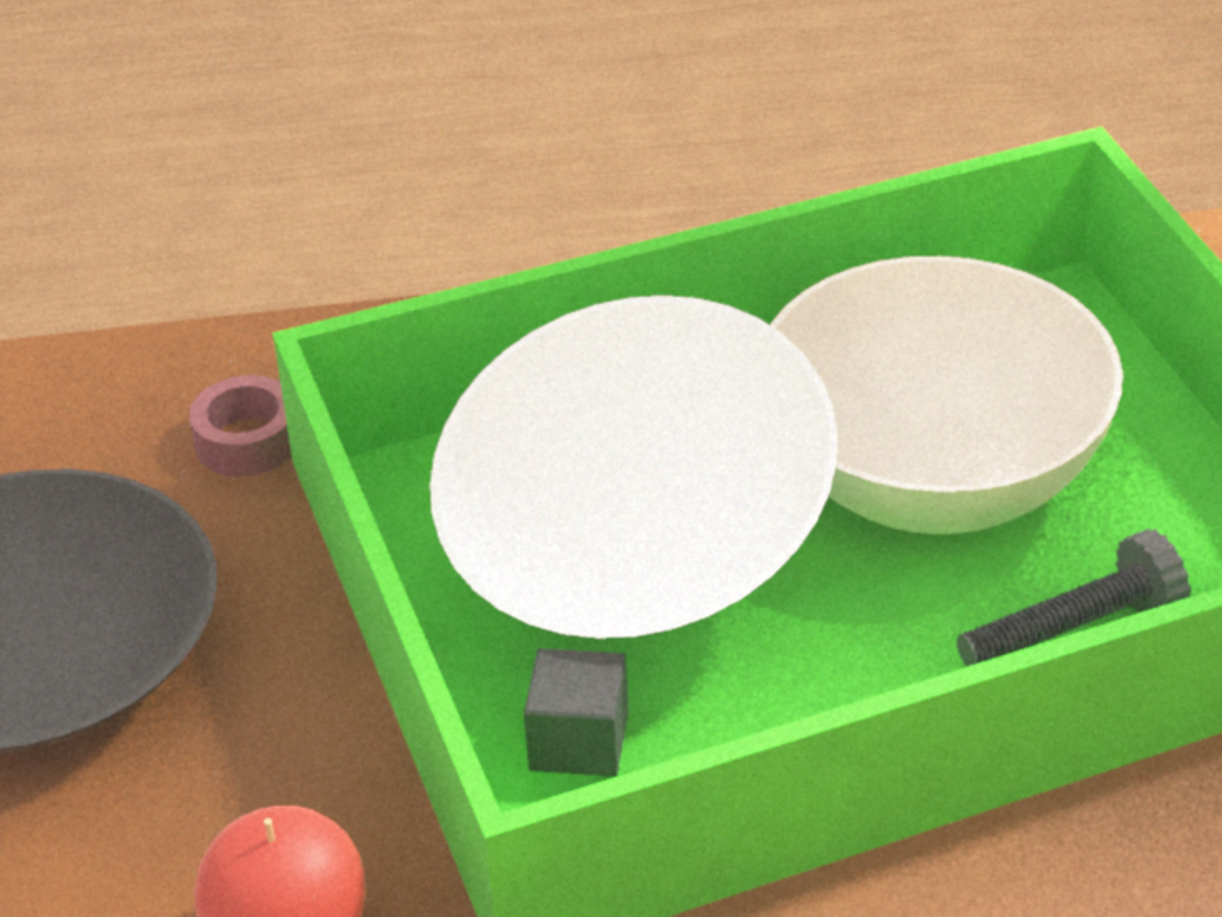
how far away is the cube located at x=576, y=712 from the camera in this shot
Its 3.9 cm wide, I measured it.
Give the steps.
Physical span: about 3.9 cm (given)
Edge pixels: (524, 709), (626, 715)
Span in the image = sqrt((626 - 524)^2 + (715 - 709)^2) = 102 px
Focal length: about 2660 px
Distance = focal length * physical span / span in the image = 2660 * 3.9 / 102 = 101.7 cm
